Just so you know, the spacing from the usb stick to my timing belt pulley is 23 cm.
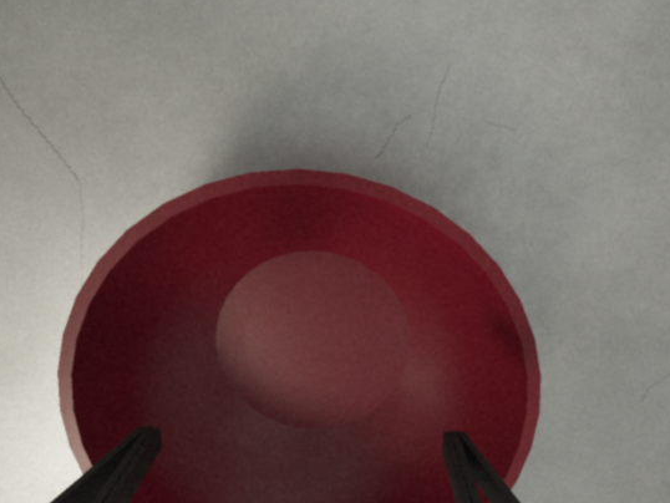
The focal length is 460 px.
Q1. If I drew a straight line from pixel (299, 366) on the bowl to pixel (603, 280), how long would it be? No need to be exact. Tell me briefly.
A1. Looks like 10 cm.

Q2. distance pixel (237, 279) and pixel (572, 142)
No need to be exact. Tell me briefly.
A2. Just about 10 cm.

